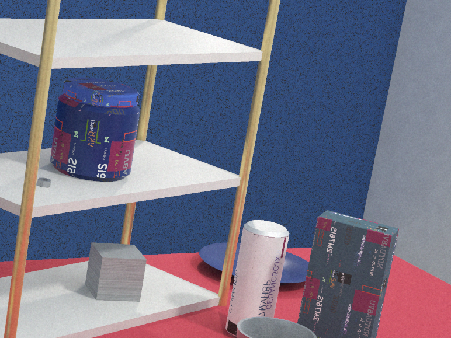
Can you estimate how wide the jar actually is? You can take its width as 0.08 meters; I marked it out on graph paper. 0.08 meters
